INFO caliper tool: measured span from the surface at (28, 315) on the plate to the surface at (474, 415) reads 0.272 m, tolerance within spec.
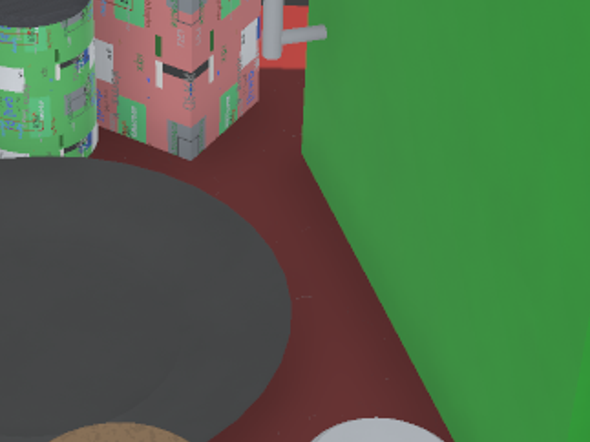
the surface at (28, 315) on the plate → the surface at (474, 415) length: 0.272 m.
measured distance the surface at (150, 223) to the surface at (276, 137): 0.138 m.
